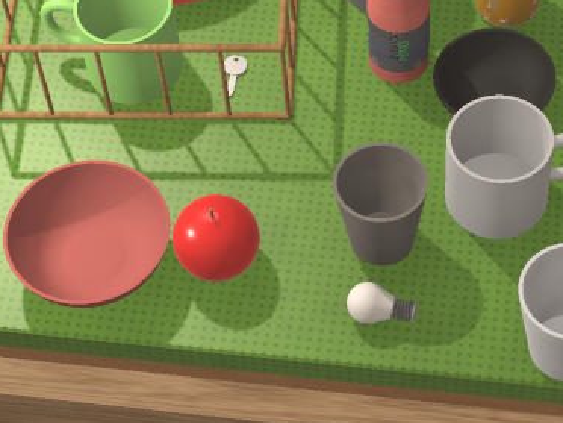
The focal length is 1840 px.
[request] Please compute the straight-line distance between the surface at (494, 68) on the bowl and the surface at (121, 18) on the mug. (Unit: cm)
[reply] 31
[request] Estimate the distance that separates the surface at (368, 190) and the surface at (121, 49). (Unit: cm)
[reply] 22
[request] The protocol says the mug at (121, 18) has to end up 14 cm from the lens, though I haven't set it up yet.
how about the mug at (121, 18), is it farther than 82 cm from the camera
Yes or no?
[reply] Yes.
